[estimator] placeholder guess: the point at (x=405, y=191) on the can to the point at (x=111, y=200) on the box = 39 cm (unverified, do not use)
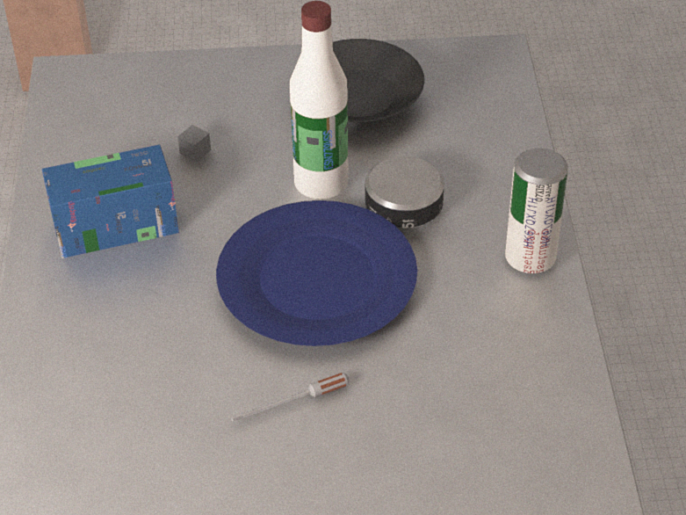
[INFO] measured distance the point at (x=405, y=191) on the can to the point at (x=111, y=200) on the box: 31 cm
